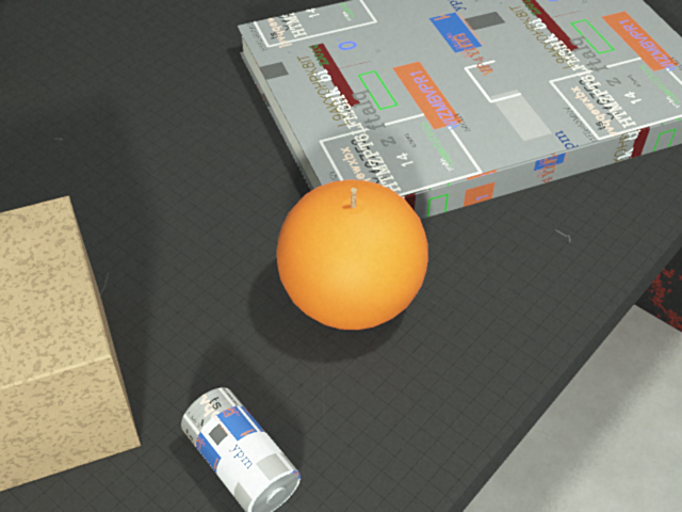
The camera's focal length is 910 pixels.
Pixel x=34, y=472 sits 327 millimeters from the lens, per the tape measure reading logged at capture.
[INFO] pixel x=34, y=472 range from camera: 327 millimeters.
